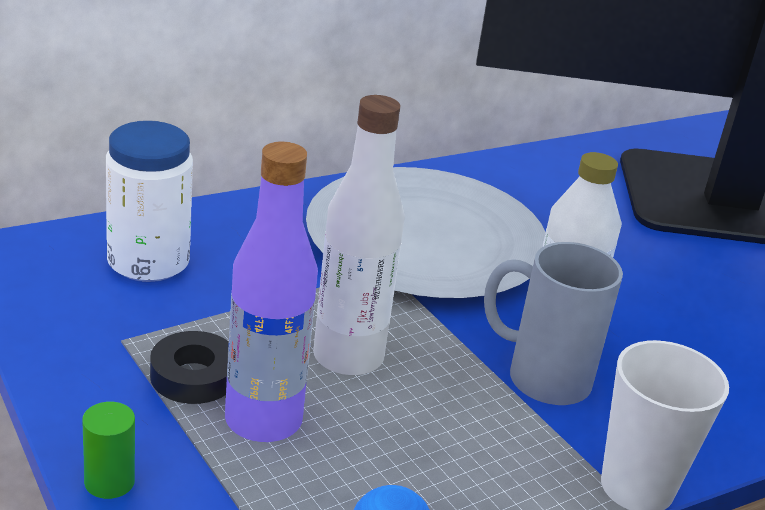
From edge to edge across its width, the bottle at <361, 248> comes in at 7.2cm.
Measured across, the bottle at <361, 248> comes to 7.2cm.
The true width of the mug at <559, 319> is 13.3cm.
